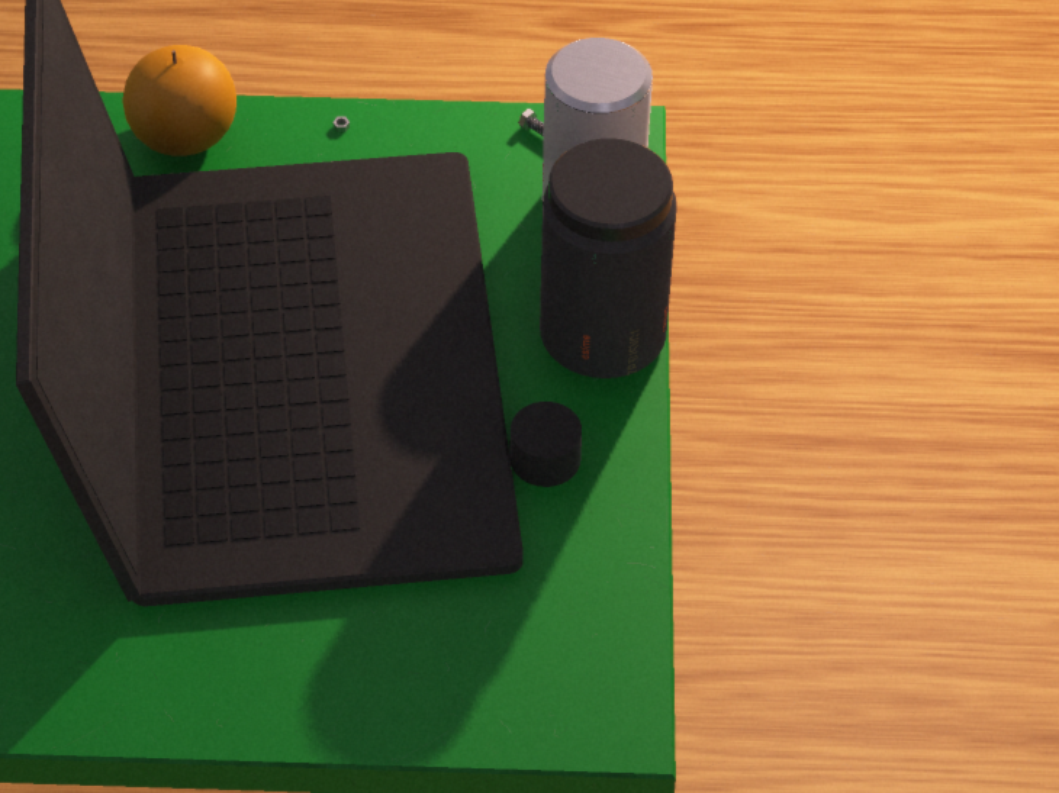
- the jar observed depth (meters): 1.46
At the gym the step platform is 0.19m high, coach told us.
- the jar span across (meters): 0.08
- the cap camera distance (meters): 1.48
